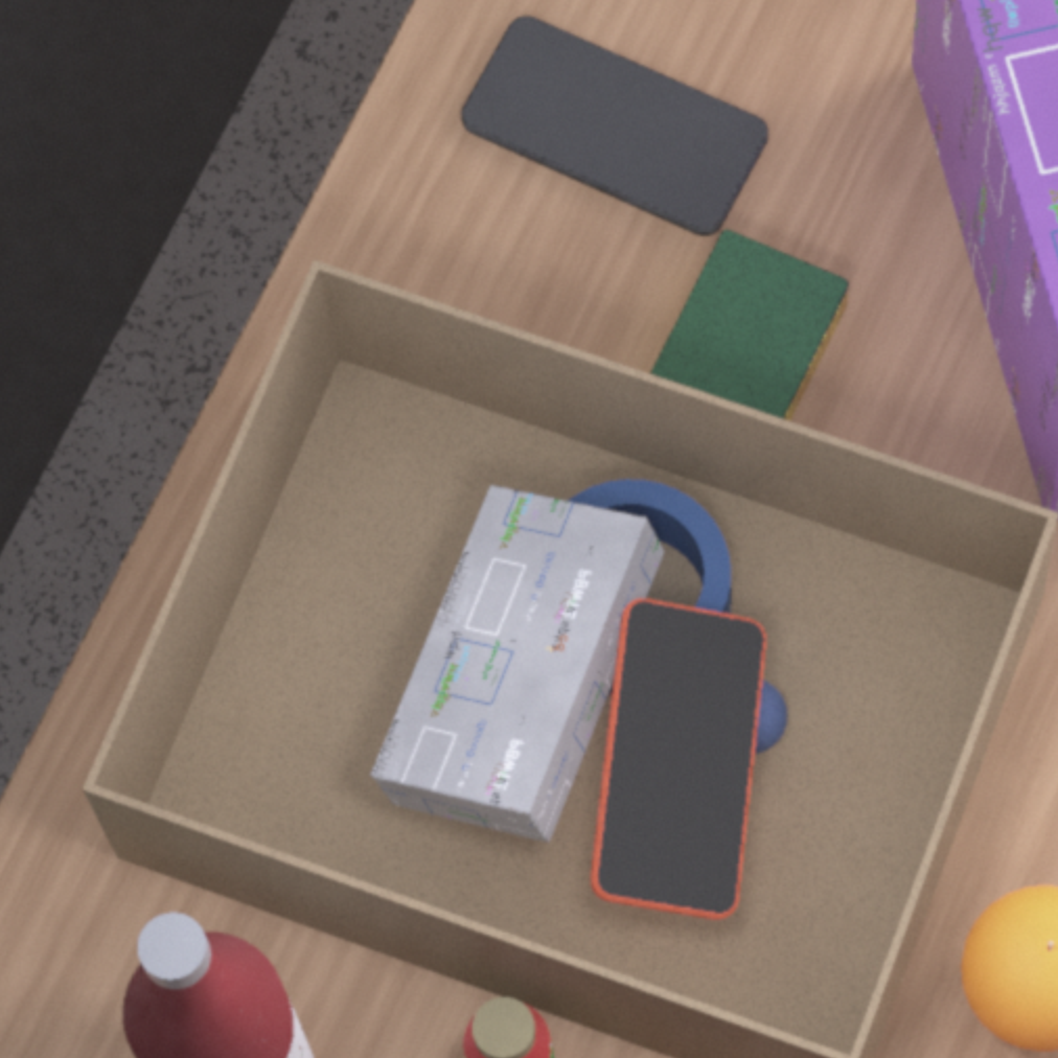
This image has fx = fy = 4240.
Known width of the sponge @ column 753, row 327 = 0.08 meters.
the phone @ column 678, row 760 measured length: 0.16 meters
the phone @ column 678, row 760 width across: 0.08 meters
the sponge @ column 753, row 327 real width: 0.08 meters
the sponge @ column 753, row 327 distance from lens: 2.33 meters
